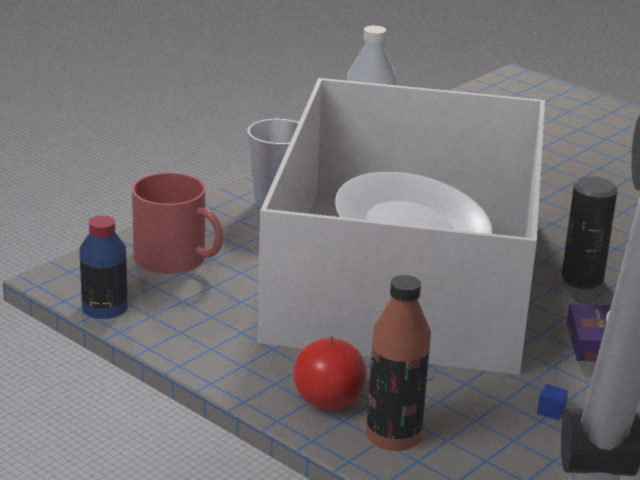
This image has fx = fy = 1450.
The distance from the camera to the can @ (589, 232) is 175.5 centimetres.
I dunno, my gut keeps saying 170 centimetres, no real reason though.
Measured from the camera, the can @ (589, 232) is 175.5 centimetres away.
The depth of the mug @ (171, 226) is 175.8 centimetres.
